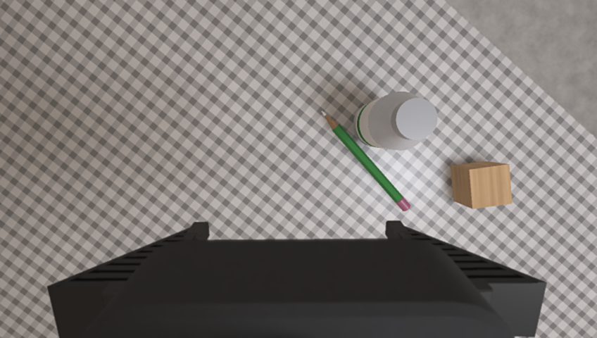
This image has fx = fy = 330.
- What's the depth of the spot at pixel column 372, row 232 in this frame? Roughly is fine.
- 37 cm
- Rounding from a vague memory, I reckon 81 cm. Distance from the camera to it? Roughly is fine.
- 37 cm
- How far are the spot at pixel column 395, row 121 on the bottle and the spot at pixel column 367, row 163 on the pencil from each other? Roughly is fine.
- 12 cm
